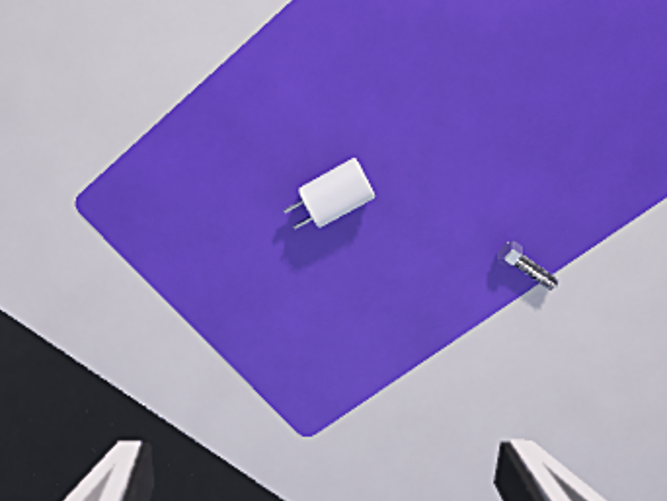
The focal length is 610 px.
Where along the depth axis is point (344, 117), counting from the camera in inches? 15.8 inches
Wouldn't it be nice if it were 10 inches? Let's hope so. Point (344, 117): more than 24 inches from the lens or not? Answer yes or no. no
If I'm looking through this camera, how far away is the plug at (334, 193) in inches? 15.3 inches
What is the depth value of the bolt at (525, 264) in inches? 17 inches
